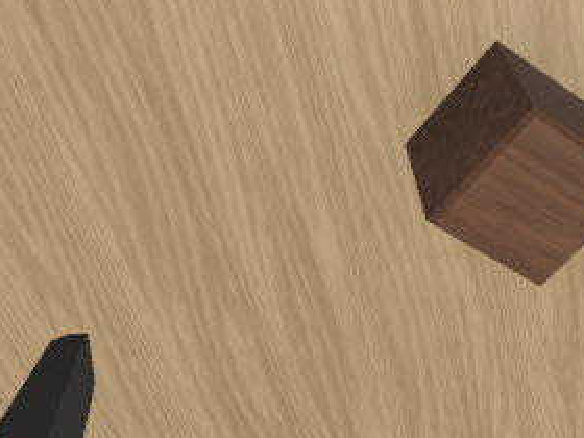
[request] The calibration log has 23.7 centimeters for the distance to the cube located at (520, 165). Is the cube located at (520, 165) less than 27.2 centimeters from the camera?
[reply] Yes
